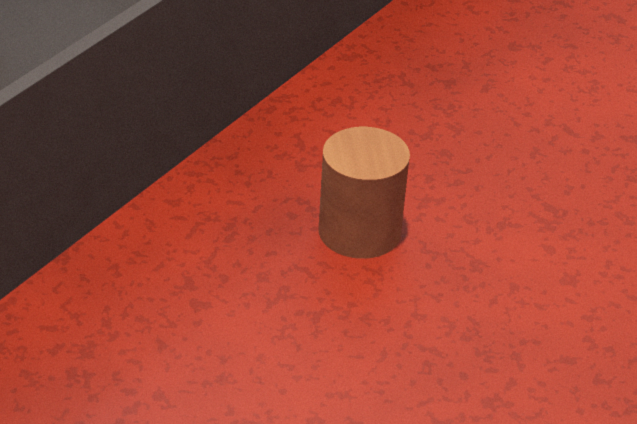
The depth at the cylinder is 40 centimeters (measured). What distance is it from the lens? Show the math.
Depth = 40.0 cm (as stated)
So the depth is 40.0 cm.
